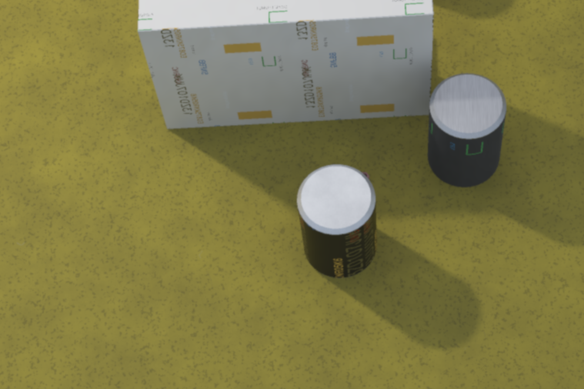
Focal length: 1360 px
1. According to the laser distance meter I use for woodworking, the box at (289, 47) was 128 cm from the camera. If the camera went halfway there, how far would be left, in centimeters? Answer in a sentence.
It works out to 64 cm.
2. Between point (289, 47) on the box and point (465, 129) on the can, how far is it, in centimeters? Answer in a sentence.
The vector from point (465, 129) on the can to point (289, 47) on the box has a length of 18 cm.
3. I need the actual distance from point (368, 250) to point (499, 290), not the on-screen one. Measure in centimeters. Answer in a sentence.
Measured point to point, point (368, 250) and point (499, 290) are 13 cm apart.
